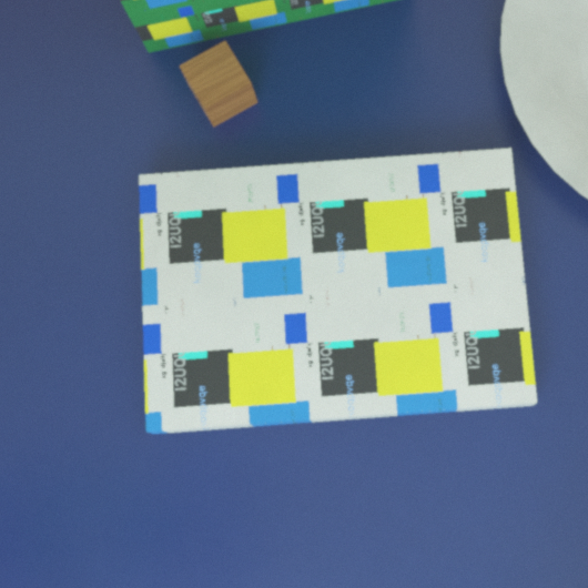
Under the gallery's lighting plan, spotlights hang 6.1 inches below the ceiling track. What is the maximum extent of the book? 9.6 inches
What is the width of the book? 6.6 inches
